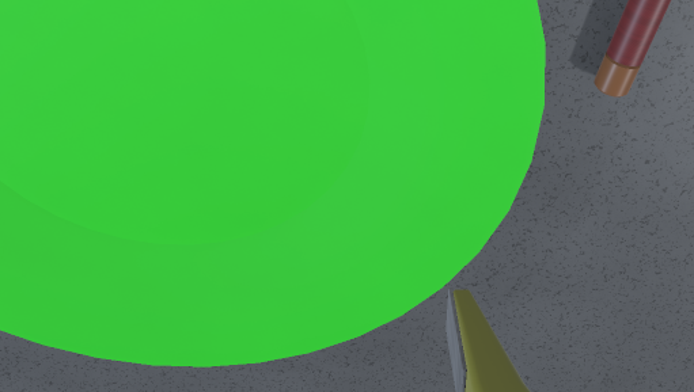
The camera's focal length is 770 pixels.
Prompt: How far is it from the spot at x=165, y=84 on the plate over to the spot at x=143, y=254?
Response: ~0.083 m

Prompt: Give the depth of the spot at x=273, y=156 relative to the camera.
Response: ~0.283 m

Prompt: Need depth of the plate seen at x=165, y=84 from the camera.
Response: ~0.264 m

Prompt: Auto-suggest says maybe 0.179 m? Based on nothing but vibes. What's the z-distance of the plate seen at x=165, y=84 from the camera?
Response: ~0.264 m

